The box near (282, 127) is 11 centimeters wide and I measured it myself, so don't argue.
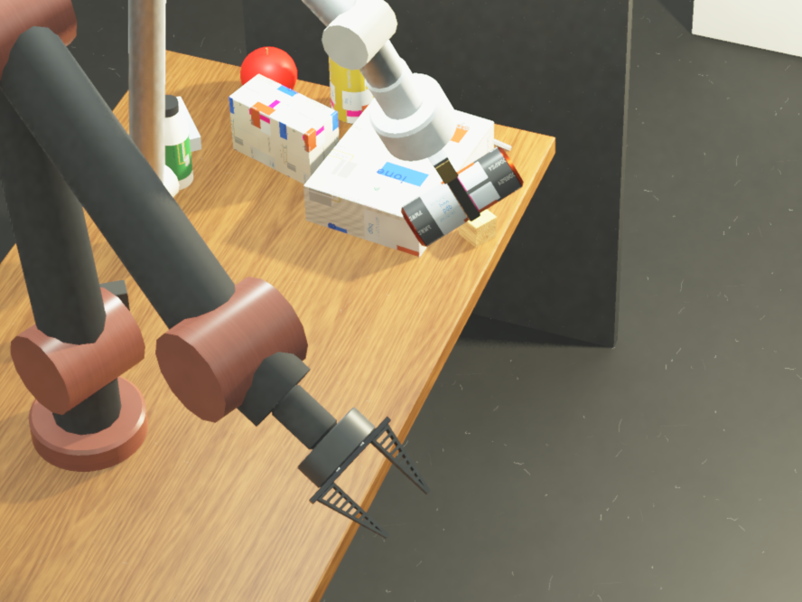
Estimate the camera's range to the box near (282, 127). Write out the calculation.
Physical span ≈ 11.0 cm (your figure)
Edge pixels: (230, 102), (329, 152)
Span in the image = √((329 - 230)² + (152 - 102)²) = 111 px
Focal length ≈ 2580 px
Depth = focal length × physical span / span in the image = 2580 × 11.0 / 111 = 255.7 cm
